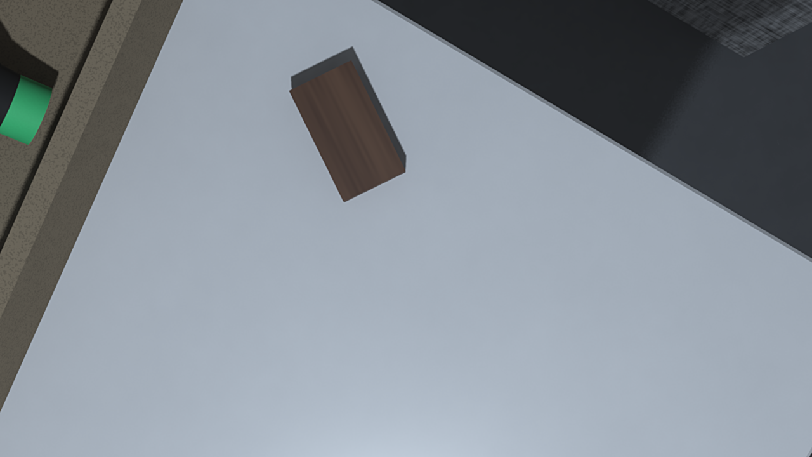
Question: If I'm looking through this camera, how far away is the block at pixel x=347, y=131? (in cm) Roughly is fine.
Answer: 64cm

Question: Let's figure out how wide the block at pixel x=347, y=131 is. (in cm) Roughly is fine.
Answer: 3cm

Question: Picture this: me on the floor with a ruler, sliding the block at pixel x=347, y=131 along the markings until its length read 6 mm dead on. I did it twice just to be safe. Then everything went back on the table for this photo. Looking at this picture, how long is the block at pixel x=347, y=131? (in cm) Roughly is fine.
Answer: 6 mm can't be right. It looks like about 6cm.

